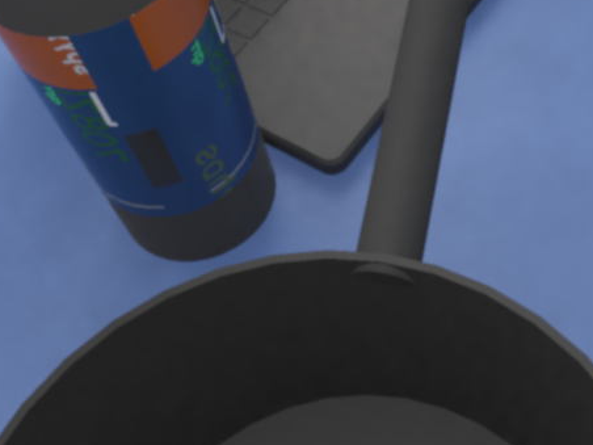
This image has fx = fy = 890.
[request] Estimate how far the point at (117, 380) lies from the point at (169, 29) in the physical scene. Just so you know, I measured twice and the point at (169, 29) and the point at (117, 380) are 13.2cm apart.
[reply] 13.2cm
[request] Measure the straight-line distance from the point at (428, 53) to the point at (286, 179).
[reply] approx. 17.1cm
